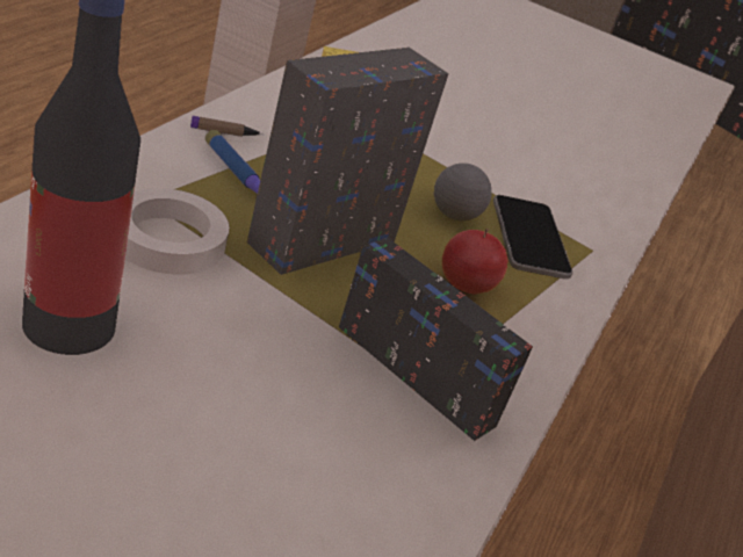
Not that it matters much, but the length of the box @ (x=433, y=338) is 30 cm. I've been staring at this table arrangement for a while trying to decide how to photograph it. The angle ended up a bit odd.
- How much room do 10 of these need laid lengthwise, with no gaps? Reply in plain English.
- It works out to 300 cm.
